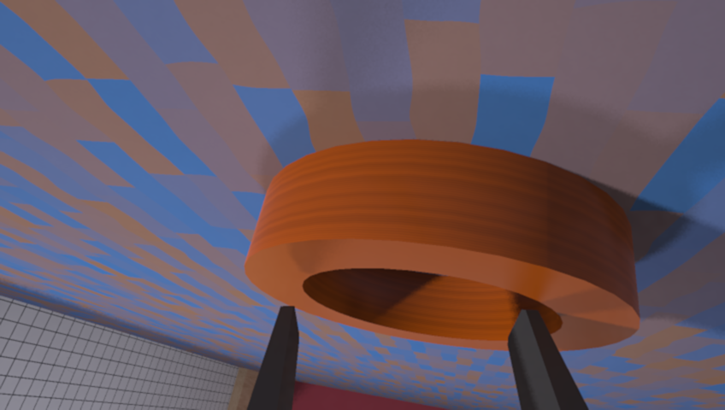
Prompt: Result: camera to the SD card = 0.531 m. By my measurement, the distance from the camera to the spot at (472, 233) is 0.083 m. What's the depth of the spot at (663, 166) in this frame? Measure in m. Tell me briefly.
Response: 0.087 m.

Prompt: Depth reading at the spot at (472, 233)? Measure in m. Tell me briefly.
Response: Depth: 0.083 m.

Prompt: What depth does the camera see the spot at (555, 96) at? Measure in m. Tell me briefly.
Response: Depth: 0.075 m.

